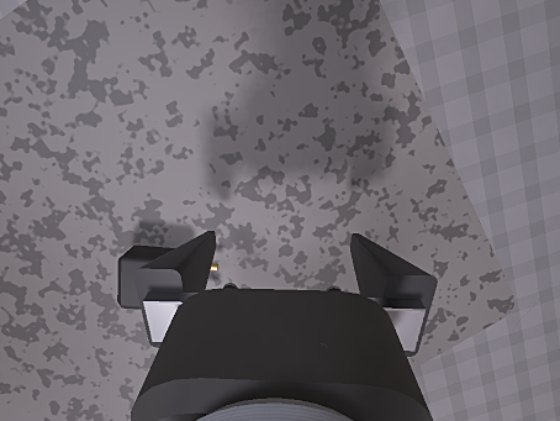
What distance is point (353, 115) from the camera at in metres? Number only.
0.187

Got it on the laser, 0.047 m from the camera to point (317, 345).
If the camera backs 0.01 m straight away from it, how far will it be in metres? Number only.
0.057

